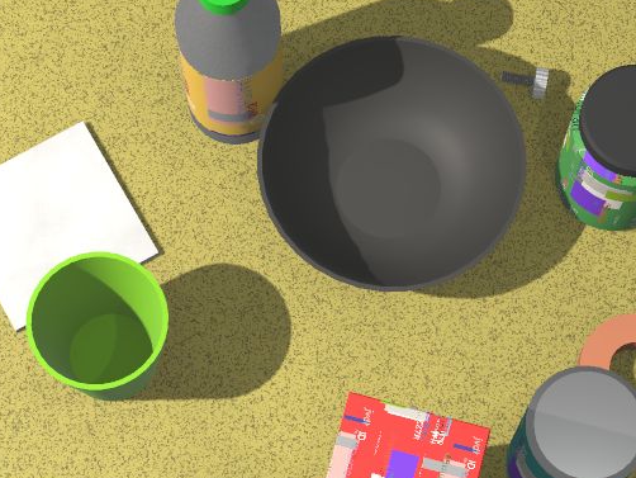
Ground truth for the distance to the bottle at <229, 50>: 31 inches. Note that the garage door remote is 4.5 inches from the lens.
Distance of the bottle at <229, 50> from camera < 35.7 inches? Yes.
